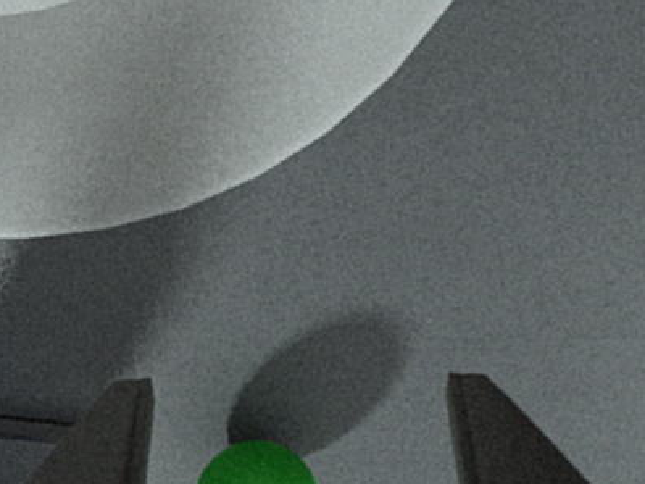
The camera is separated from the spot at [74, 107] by 221 millimetres.
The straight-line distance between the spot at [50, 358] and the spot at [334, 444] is 95 millimetres.
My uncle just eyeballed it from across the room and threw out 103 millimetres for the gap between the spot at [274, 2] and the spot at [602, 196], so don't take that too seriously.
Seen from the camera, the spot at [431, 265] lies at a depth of 275 millimetres.
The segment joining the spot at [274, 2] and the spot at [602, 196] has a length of 105 millimetres.
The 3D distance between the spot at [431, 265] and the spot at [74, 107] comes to 106 millimetres.
